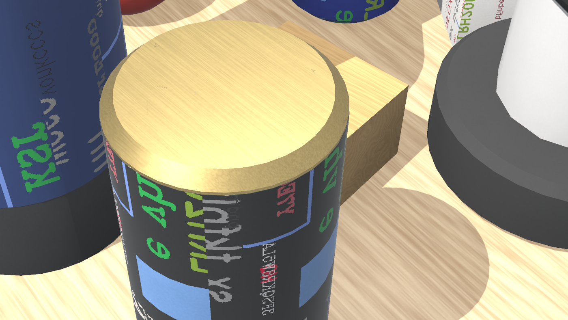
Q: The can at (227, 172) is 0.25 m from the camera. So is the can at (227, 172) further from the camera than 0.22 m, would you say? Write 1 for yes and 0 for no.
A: 1
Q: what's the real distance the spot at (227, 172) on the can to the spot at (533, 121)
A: 0.212 m
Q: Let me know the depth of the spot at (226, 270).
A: 0.277 m
